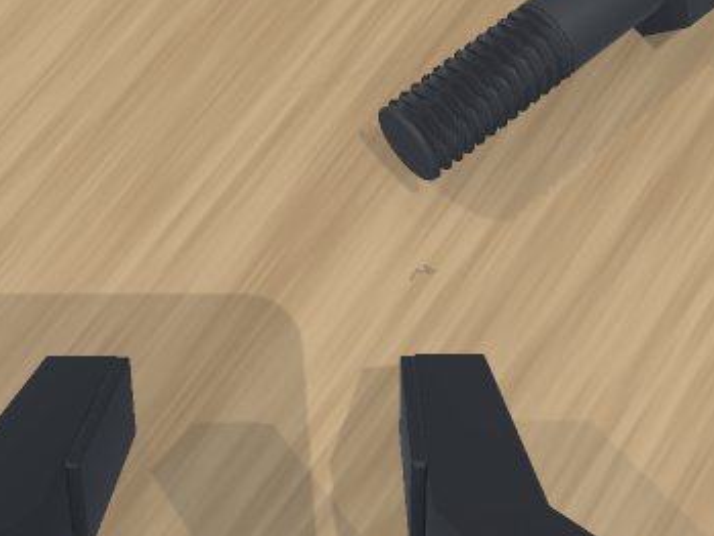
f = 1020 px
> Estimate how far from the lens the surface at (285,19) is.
14.8 cm.
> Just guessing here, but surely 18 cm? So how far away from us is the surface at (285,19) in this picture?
14.8 cm.
